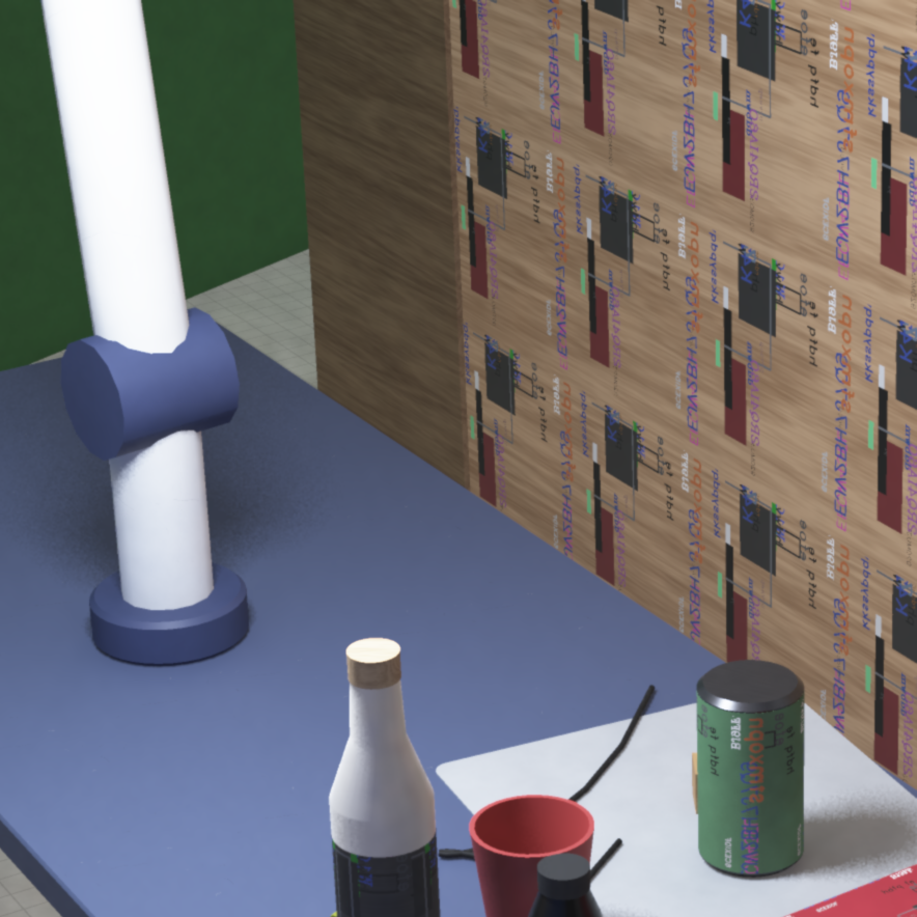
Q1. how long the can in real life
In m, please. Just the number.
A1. 0.13

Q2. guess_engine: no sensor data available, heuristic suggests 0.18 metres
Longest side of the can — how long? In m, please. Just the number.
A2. 0.13

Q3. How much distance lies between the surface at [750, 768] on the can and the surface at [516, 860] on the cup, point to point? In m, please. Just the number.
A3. 0.18

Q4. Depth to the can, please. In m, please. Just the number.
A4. 1.99

